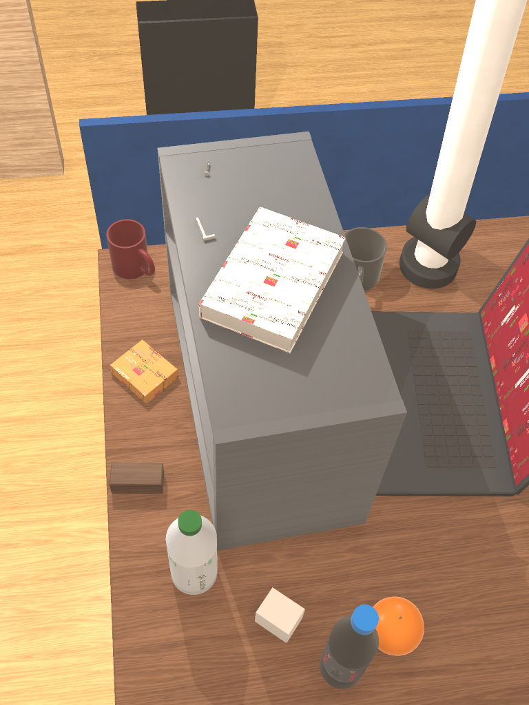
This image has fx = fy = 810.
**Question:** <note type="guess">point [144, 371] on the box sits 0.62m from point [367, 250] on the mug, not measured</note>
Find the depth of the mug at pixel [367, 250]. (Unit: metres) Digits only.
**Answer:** 1.51

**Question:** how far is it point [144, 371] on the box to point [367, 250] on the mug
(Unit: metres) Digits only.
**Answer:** 0.478

